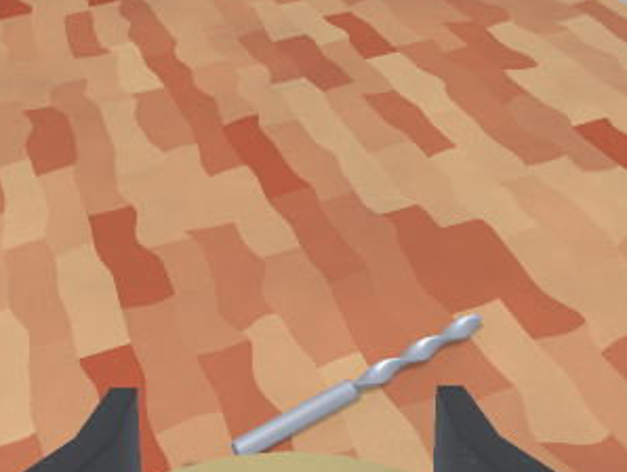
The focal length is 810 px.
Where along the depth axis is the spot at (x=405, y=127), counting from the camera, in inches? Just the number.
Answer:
11.9
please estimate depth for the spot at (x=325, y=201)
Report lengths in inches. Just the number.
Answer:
10.7
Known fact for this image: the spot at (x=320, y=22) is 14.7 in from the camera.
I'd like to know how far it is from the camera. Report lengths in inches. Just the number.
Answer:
14.7
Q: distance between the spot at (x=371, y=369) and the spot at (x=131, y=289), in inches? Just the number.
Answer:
3.1
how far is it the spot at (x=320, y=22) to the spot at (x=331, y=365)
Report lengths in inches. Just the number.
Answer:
8.1
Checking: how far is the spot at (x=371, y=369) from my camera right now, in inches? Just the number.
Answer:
8.3
